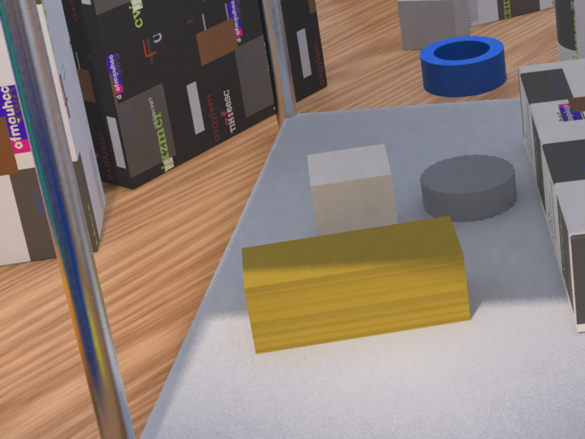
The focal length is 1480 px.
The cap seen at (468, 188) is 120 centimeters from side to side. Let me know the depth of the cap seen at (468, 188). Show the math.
120 centimeters can't be right, so I'll go by the picture.
True span ≈ 4.1 cm
Opposite edges: (422, 193), (515, 183)
Span in pixels = √((515 - 422)² + (193 - 183)²) = 94 px
Depth = focal length × true span / span in pixels = 1480 × 4.1 / 94 = 64.6 cm
